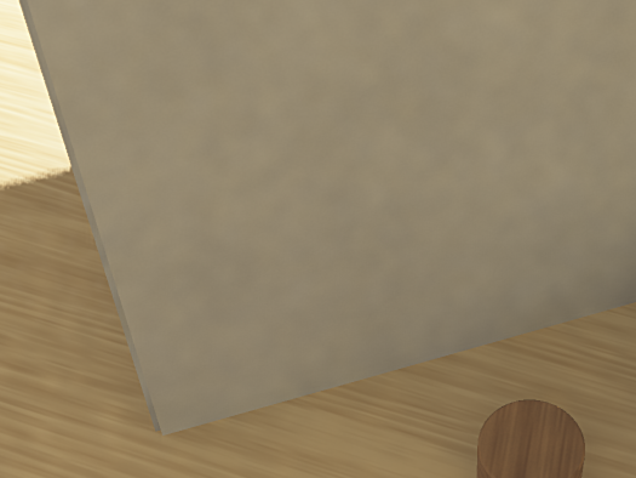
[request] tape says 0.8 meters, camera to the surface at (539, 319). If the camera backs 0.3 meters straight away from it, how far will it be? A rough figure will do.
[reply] 1.1 meters
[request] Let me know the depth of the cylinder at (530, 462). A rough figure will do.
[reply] 0.71 meters
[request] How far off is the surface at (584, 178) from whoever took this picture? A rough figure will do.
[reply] 0.71 meters
